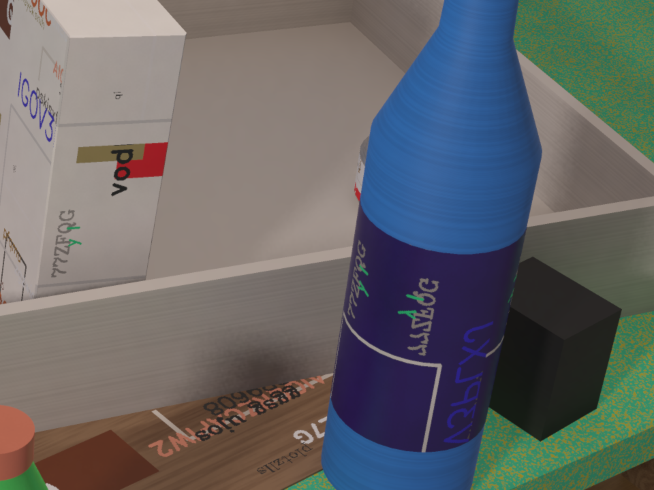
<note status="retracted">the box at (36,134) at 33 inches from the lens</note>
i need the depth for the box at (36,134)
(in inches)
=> 32.6
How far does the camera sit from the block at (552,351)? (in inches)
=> 34.2
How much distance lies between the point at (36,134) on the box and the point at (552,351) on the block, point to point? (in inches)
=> 10.9
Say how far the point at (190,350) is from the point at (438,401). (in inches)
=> 5.6
